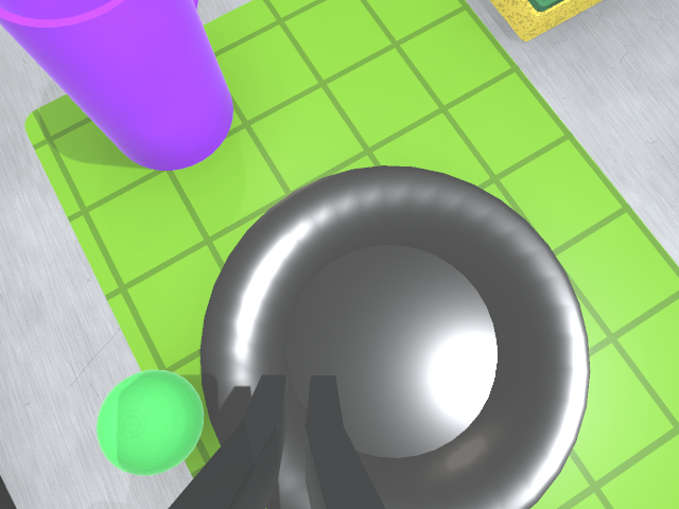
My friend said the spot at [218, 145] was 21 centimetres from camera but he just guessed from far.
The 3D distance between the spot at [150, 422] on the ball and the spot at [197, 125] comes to 13.6 centimetres.
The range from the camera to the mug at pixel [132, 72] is 19.3 centimetres.
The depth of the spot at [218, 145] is 27.2 centimetres.
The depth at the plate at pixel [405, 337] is 24.1 centimetres.
